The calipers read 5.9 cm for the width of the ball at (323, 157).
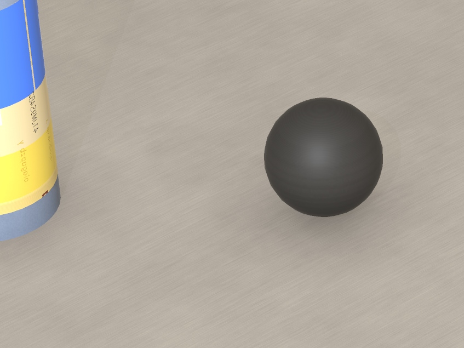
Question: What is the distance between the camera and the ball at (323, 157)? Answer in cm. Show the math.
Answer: True size = 5.9 cm (given)
Opposite edges: (264, 157), (382, 157)
Size in the image = 382 − 264 = 118 px
Focal length ≈ 2490 px
Depth = focal length × true size ÷ size in the image = 2490 × 5.9 ÷ 118 = 124.5 cm
